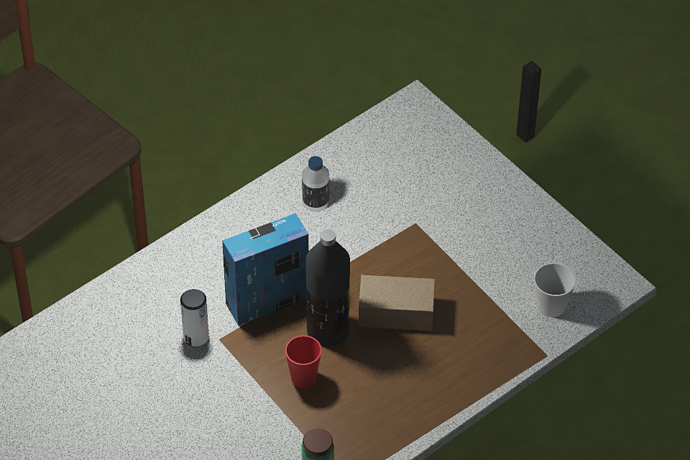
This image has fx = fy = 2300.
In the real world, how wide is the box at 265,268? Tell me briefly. Probably around 18 centimeters.
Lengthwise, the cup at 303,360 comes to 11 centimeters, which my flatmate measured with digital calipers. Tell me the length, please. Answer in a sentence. It's 11 centimeters long.
